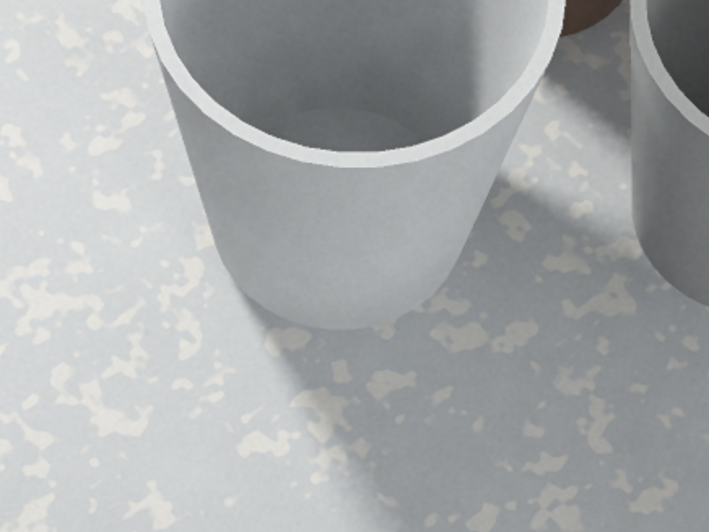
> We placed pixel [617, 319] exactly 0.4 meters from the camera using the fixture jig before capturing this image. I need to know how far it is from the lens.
0.4 meters
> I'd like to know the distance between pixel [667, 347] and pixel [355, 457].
0.05 meters
